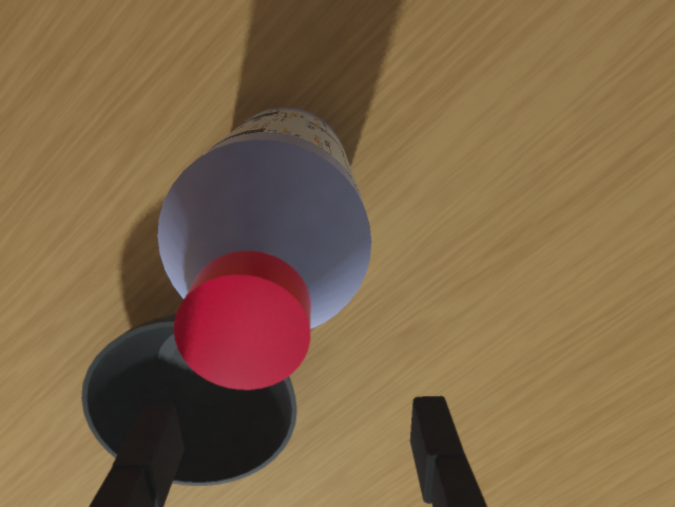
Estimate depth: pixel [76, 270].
27cm
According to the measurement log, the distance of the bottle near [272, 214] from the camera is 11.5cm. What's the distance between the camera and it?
11.5cm
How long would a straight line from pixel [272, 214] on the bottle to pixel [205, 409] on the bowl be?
24.2cm
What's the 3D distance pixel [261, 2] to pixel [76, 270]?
19.2cm
